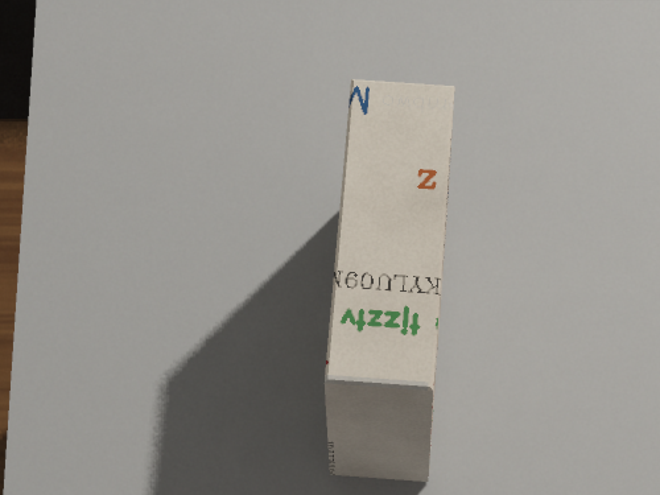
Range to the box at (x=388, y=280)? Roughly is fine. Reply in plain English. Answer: Estimated at 66 centimeters.
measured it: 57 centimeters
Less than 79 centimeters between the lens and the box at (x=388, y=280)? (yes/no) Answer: yes
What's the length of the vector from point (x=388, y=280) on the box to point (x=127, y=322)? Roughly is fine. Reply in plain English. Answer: Straight line: 9 centimeters.
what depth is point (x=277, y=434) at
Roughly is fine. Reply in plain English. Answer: That's 63 centimeters.
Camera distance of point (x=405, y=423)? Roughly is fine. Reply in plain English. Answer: 58 centimeters from the camera.
